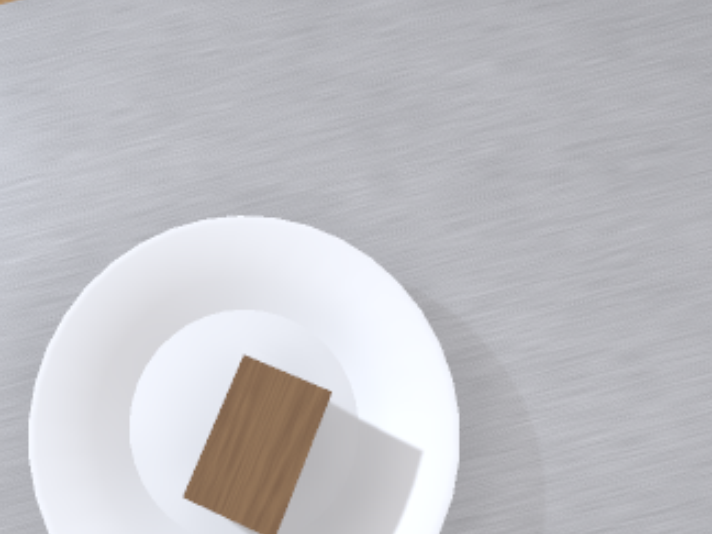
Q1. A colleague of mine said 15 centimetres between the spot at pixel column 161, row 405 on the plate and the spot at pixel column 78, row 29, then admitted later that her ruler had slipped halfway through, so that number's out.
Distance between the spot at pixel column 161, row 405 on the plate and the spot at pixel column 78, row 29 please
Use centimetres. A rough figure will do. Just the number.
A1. 18

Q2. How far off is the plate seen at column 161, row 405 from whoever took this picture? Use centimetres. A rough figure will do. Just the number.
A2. 29

